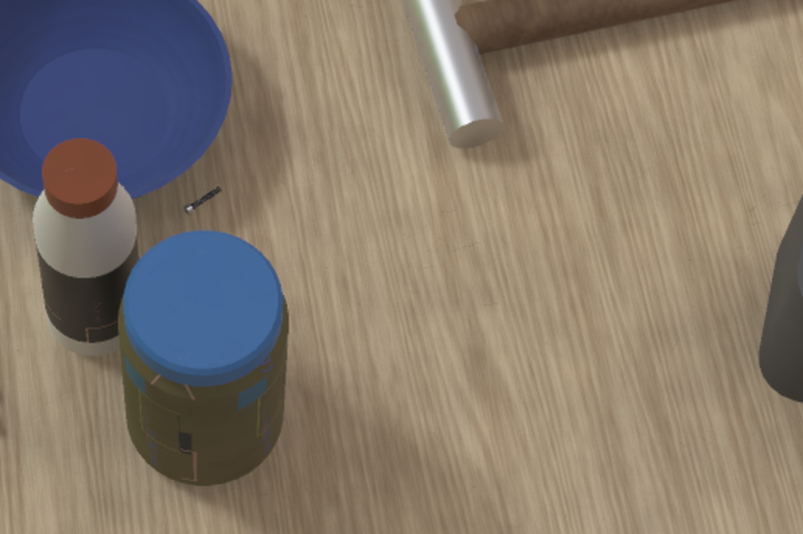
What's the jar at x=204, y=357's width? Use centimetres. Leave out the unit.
6.6
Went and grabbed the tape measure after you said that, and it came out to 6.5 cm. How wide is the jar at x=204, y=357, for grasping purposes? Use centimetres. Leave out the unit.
6.5
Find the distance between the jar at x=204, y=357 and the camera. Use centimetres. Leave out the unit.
94.4
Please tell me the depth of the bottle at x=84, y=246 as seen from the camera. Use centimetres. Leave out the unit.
98.5
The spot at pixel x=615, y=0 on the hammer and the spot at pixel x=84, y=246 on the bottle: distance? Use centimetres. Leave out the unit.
30.3
